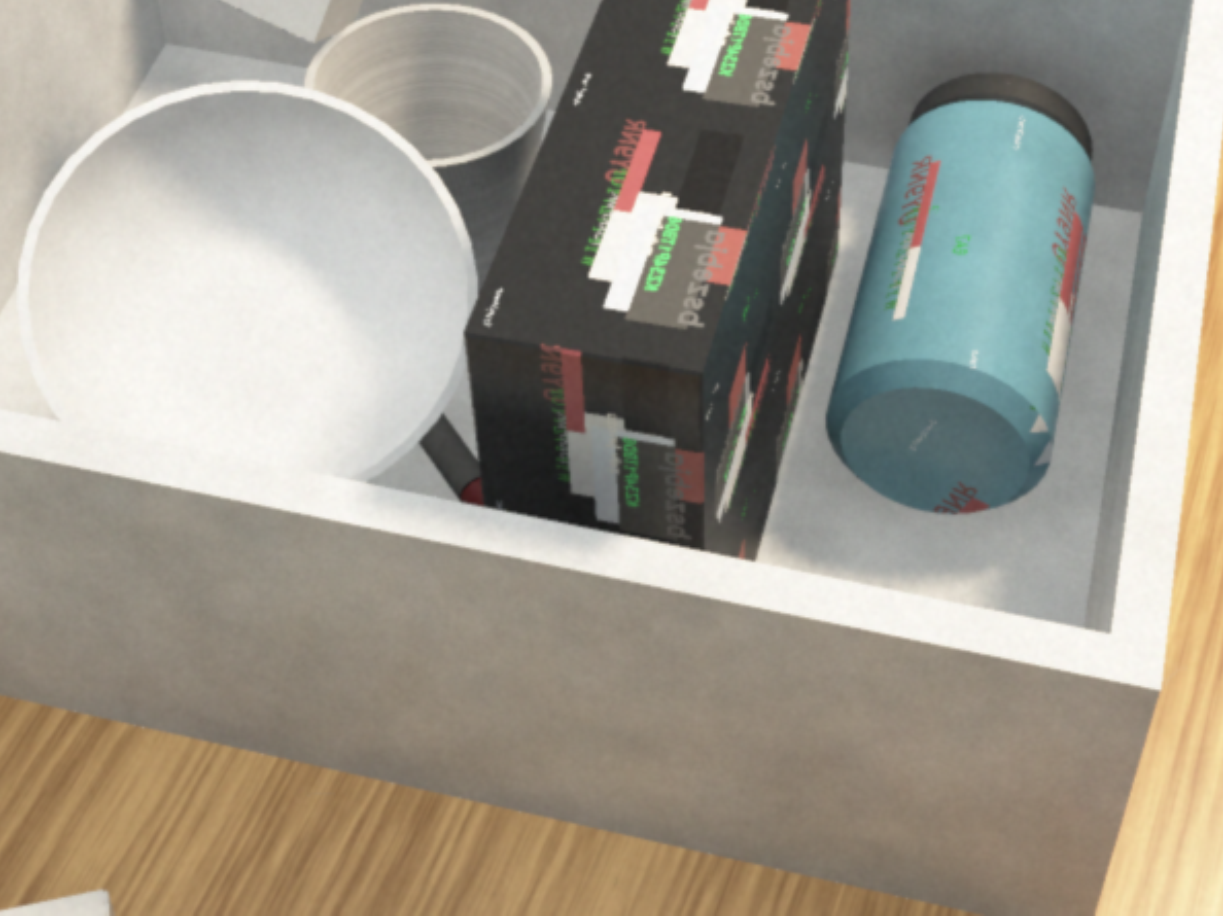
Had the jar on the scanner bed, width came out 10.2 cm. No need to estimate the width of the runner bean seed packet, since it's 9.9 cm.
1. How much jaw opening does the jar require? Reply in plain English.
10.2 cm wide.
